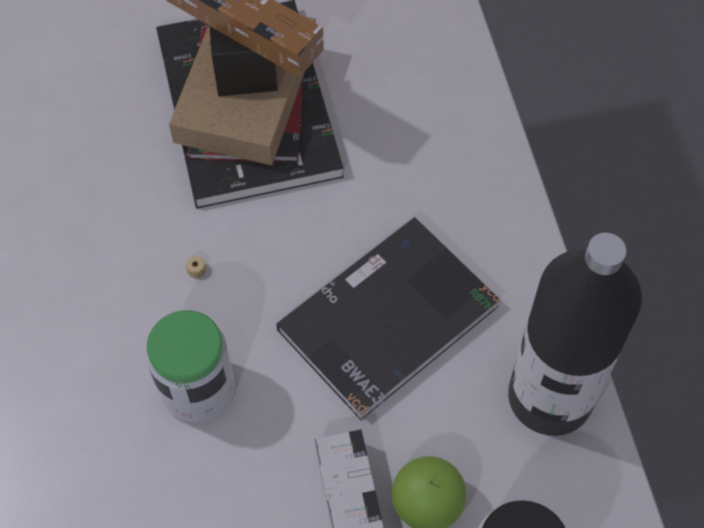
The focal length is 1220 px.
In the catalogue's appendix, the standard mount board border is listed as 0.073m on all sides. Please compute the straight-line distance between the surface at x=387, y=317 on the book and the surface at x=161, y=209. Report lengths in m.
0.286m
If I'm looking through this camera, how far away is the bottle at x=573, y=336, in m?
1.023m
